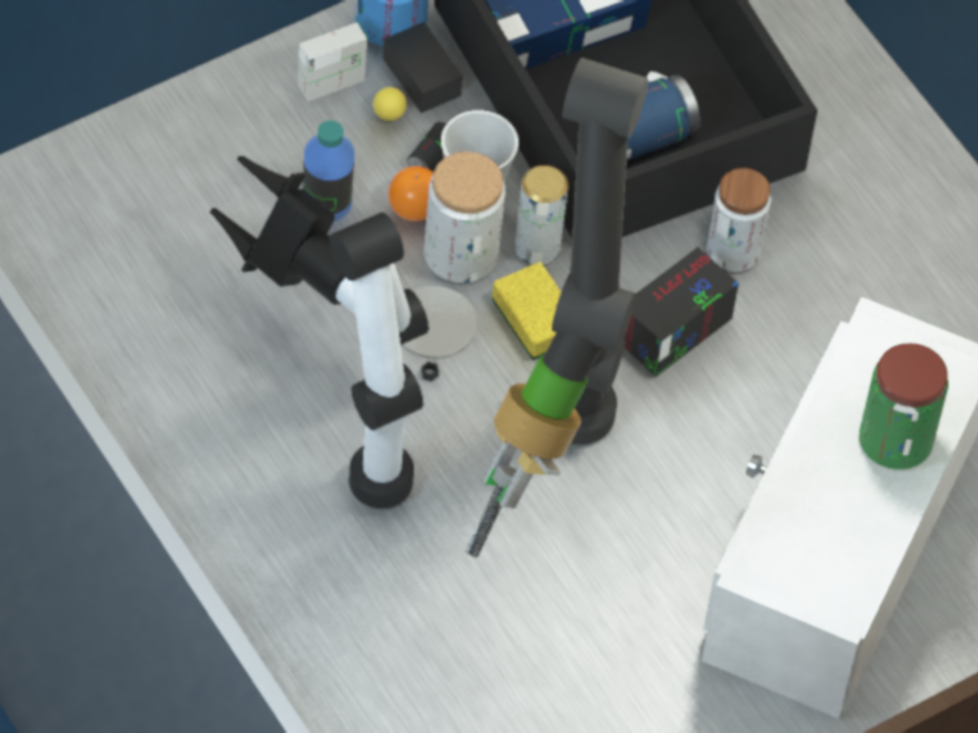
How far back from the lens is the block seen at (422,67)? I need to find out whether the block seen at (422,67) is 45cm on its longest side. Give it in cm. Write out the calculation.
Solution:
True size ≈ 10.3 cm
Opposite edges: (398, 32), (446, 101)
Apparent size = √((446 − 398)² + (101 − 32)²) = 84 px
Focal length ≈ 4540 px
Distance from the camera = focal length × true size / apparent size = 4540 × 10.3 / 84 = 556.7 cm
